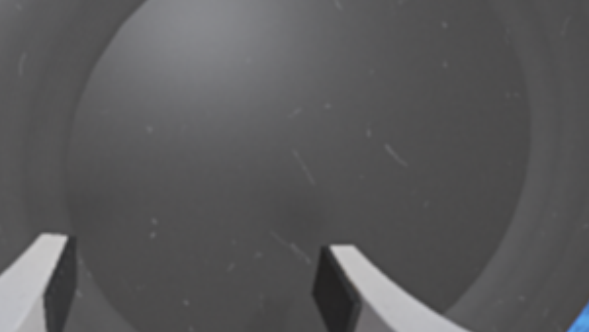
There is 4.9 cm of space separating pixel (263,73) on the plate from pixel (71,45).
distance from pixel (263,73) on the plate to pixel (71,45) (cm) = 4.9
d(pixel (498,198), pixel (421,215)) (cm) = 3
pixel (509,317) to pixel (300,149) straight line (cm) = 11.2
